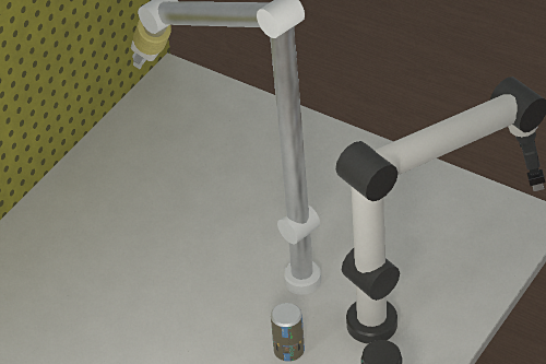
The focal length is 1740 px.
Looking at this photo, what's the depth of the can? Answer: 12 feet, roughly.
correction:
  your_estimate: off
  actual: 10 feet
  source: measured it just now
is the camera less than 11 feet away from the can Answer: yes
